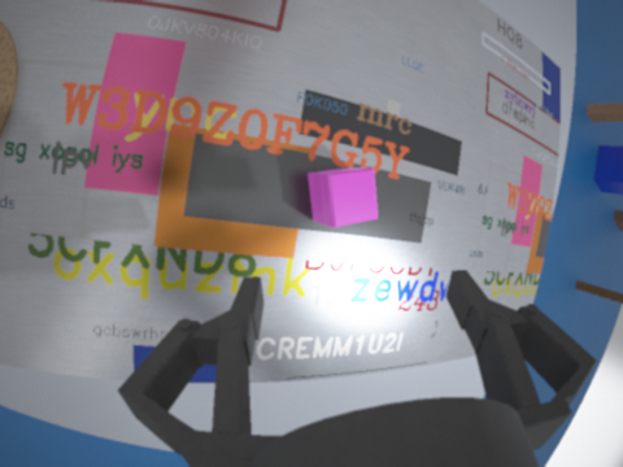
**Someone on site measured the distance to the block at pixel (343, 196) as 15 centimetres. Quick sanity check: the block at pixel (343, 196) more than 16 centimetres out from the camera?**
No

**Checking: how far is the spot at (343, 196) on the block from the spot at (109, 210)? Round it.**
10 centimetres

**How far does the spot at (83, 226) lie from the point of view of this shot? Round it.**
13 centimetres

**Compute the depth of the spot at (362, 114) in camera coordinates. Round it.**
17 centimetres

